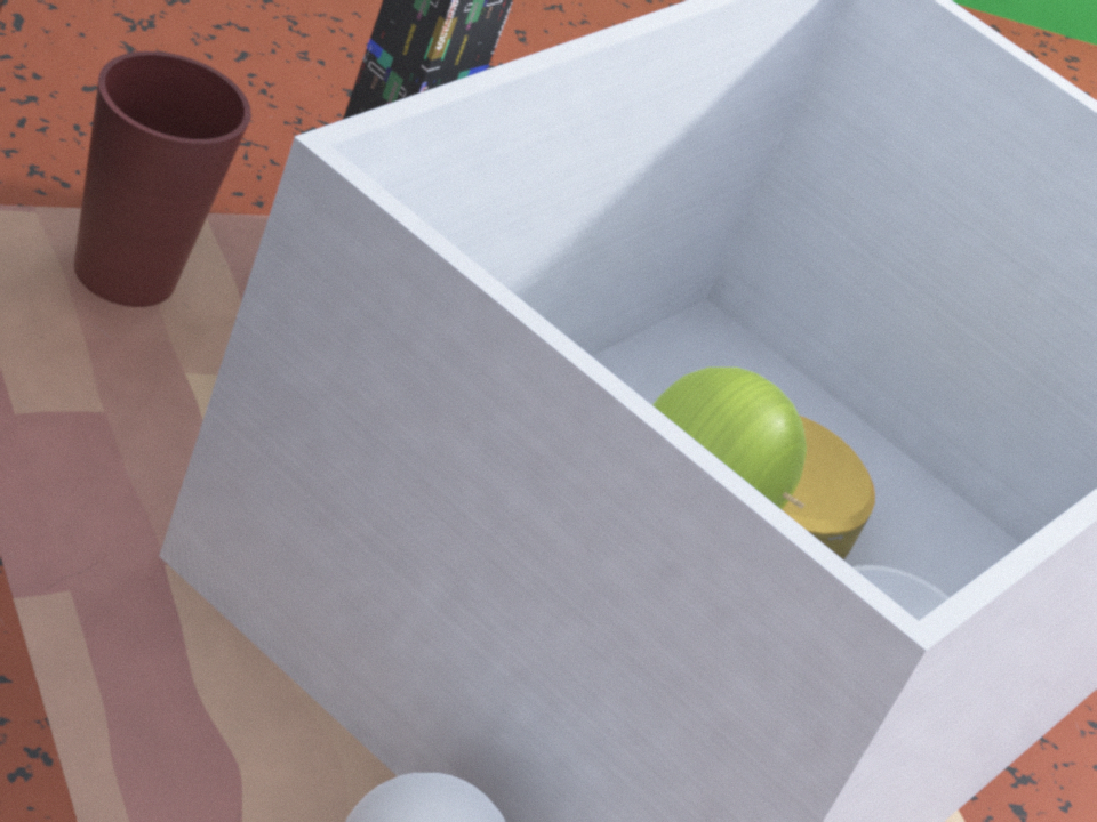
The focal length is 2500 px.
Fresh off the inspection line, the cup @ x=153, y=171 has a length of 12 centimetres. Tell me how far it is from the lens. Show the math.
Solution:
Real span ≈ 12.0 cm (your figure)
Edges: (146, 306), (180, 55)
Span in the image = √((180 − 146)² + (306 − 55)²) = 253 px
Depth = focal length × real span ÷ span in the image = 2500 × 12.0 ÷ 253 = 118.6 cm
